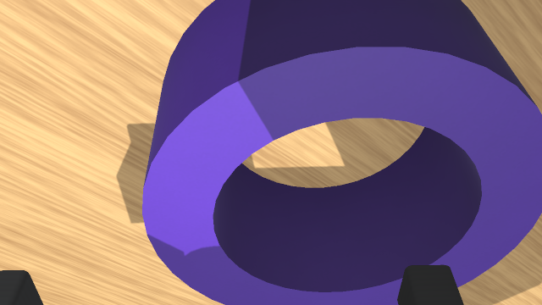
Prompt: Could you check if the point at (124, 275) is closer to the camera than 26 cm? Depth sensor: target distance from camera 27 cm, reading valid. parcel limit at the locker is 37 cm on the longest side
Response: No.

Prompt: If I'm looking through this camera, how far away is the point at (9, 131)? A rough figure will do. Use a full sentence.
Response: The distance from the camera to the point at (9, 131) is 20 cm.

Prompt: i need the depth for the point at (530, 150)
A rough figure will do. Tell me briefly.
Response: The depth of the point at (530, 150) is 14 cm.

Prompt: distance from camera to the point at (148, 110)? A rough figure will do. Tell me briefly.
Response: The scene depth at the point at (148, 110) is 19 cm.

